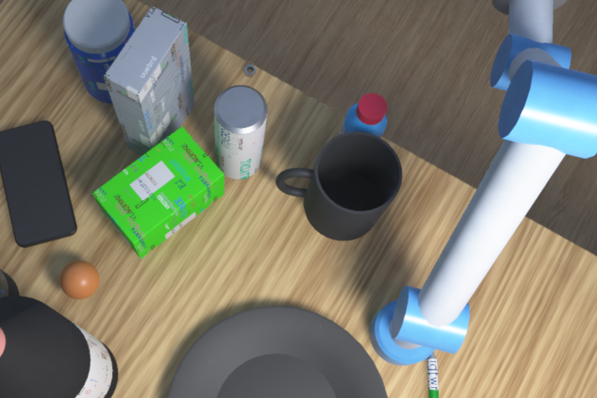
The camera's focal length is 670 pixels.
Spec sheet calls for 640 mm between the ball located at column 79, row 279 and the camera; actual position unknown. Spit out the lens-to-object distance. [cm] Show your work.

Physical size ≈ 4.1 cm
Edges: (59, 279), (99, 279)
Apparent size = 99 − 59 = 40 px
Distance from the camera = focal length × physical size / apparent size = 670 × 4.1 / 40 = 68.7 cm
